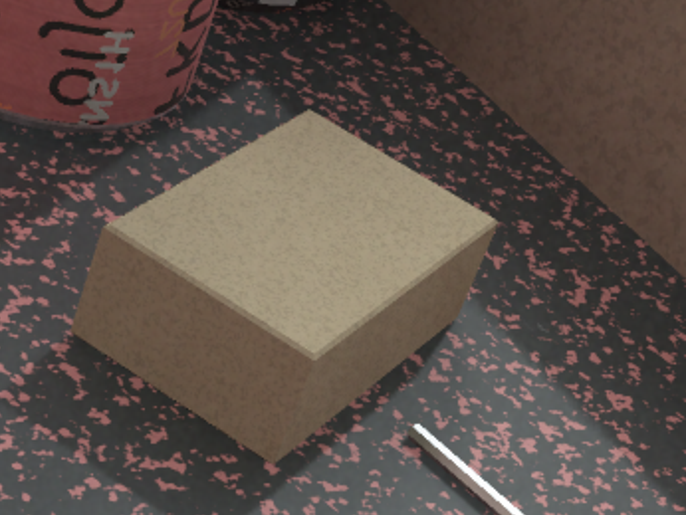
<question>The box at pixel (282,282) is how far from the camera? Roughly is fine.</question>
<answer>41 cm</answer>
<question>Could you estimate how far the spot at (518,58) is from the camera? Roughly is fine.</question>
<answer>55 cm</answer>
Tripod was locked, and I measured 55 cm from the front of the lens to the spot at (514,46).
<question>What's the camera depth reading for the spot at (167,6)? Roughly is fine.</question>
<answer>47 cm</answer>
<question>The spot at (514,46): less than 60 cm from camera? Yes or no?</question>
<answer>yes</answer>
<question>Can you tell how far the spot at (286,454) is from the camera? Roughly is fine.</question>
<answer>41 cm</answer>
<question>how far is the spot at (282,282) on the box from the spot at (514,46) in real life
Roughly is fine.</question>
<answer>16 cm</answer>
